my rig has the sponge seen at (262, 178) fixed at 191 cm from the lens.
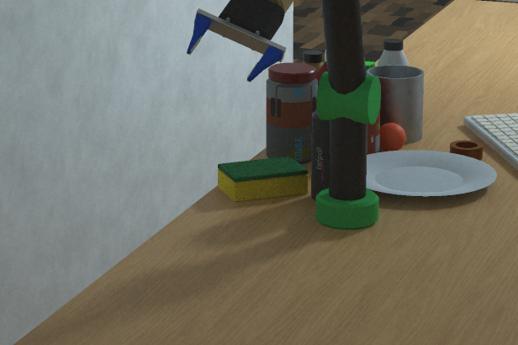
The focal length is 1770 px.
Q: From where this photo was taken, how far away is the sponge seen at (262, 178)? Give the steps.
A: Distance: about 191.0 cm (your figure)
So the depth is 191.0 cm.
